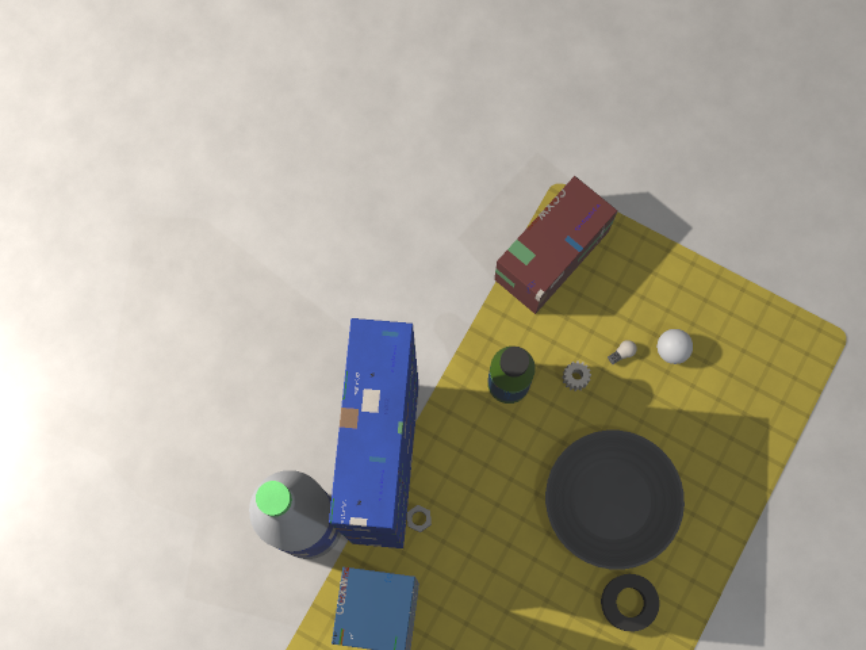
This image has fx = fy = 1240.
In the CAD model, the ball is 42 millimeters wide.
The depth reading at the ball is 1565 millimeters.
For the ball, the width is 42 millimeters.
